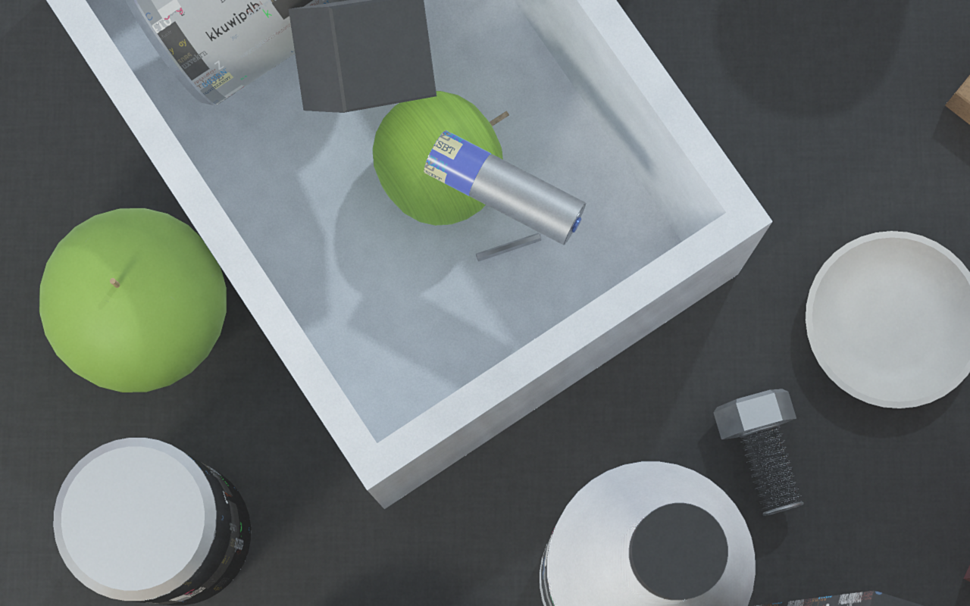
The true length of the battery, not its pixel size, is 7.1 cm.
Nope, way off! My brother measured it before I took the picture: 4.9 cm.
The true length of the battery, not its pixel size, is 4.9 cm.
